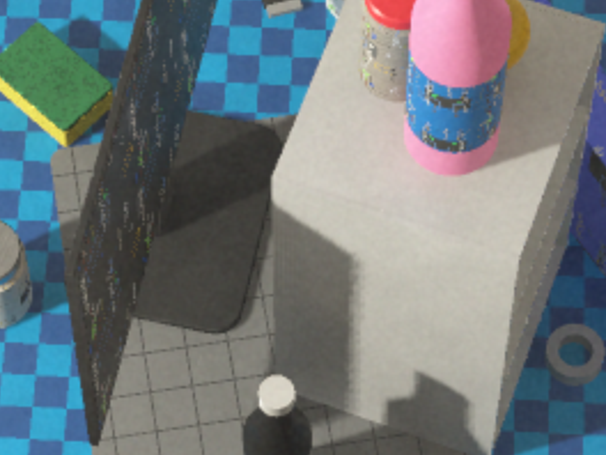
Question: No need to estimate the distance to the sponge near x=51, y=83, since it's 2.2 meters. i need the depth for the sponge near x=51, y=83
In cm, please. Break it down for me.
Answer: Distance from the camera = 220.0 cm (from the question)
There's nothing to calculate: the depth is 220.0 cm.
